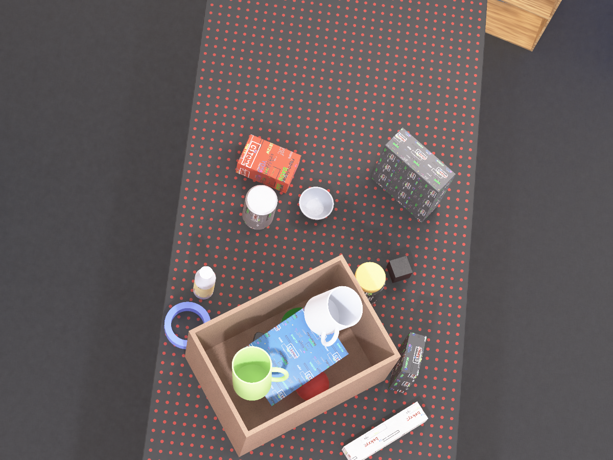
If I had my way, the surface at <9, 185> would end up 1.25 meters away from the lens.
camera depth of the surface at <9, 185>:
4.29 meters
